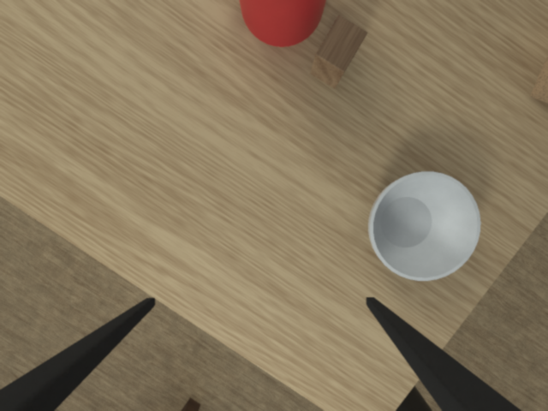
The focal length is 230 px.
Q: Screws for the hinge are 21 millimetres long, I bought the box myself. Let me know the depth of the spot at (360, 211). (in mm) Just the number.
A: 250
